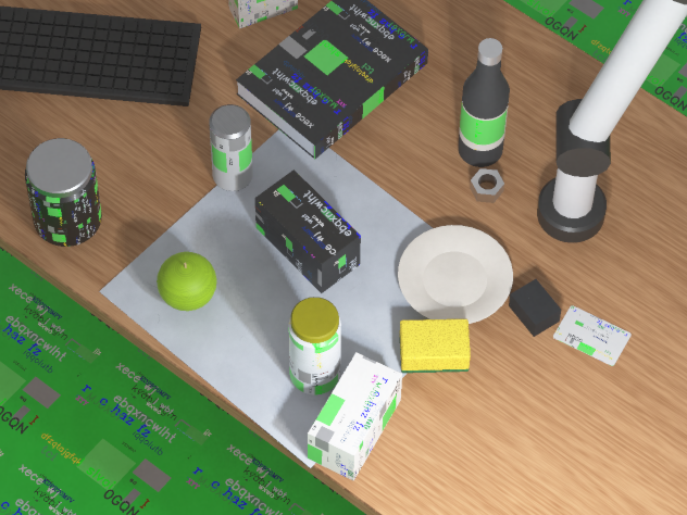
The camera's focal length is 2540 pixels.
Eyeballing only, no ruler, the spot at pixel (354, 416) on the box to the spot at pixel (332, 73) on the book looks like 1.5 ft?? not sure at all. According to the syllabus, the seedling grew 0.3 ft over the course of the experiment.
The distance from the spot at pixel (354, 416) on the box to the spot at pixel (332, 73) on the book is 1.8 ft.
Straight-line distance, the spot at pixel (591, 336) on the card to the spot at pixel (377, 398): 1 ft.
